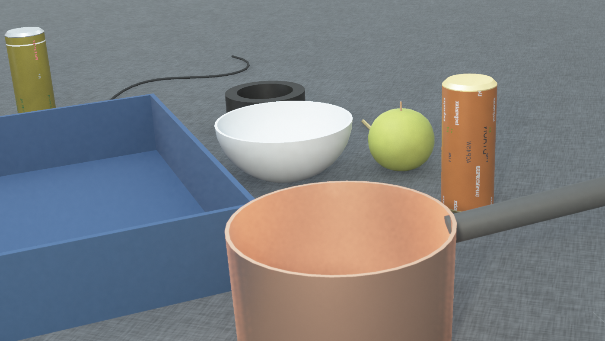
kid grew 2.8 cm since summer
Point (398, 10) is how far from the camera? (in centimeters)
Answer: The depth is 192.1 cm.
